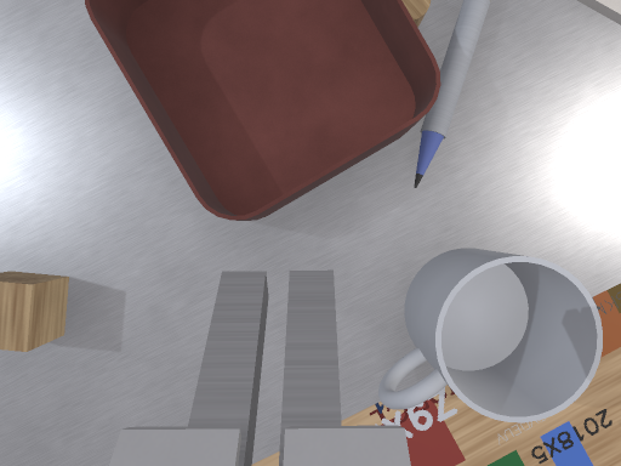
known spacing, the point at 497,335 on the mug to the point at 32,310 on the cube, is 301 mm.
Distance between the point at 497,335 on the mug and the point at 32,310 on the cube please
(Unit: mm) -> 301 mm
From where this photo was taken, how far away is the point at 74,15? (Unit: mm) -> 306 mm
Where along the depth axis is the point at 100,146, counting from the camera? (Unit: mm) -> 308 mm
